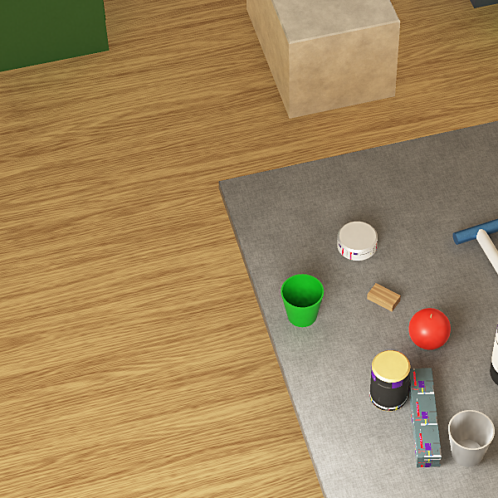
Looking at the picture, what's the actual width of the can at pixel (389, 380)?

Roughly 0.07 meters

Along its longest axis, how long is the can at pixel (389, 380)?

Roughly 0.12 meters

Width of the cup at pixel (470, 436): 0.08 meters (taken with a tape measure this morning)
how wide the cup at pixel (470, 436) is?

0.08 meters

